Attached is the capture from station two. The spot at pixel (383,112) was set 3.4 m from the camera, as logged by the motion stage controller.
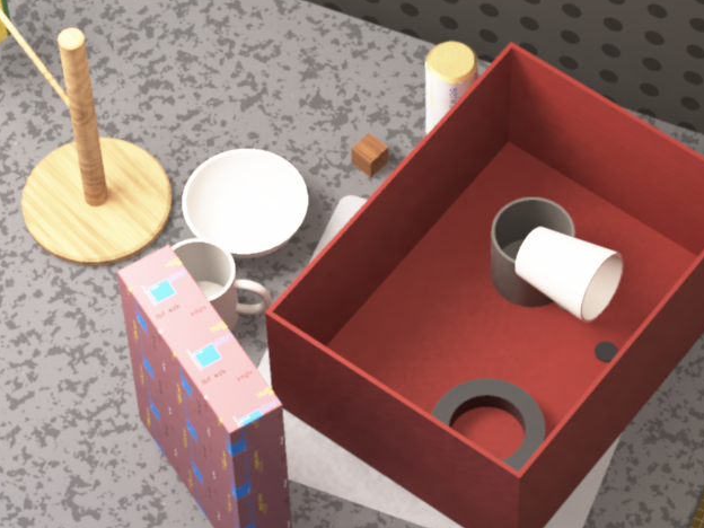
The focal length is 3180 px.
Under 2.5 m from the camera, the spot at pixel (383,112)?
No.

